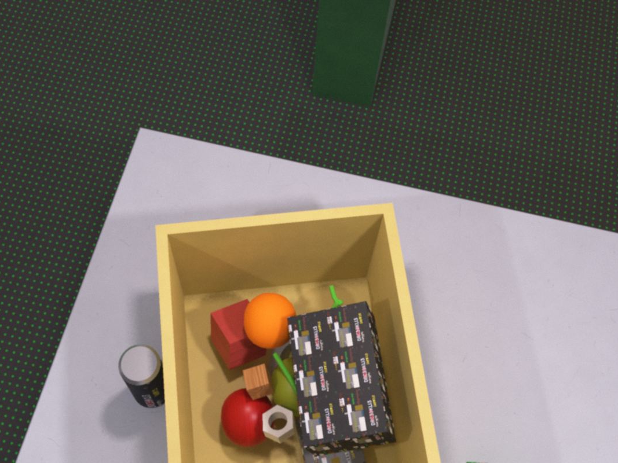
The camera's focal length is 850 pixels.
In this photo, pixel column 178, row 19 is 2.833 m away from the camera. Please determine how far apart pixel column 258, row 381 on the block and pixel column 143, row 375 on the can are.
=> 0.178 m
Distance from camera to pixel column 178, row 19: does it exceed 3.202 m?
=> No
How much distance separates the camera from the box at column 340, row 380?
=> 1.239 m
